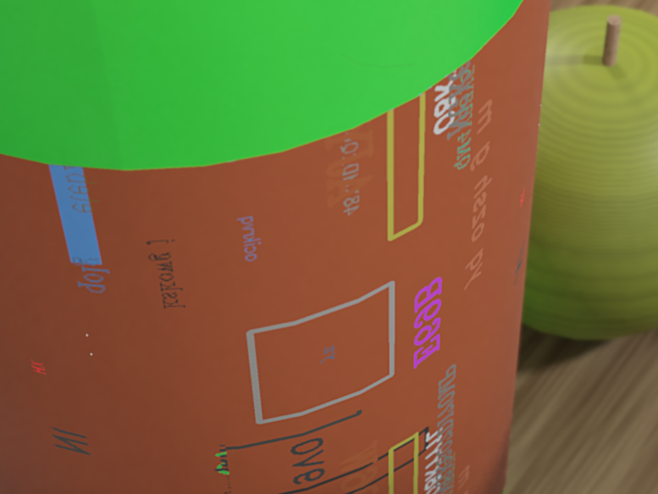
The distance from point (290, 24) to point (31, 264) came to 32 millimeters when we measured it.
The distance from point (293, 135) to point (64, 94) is 16 millimeters.
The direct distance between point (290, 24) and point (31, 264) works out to 32 millimeters.
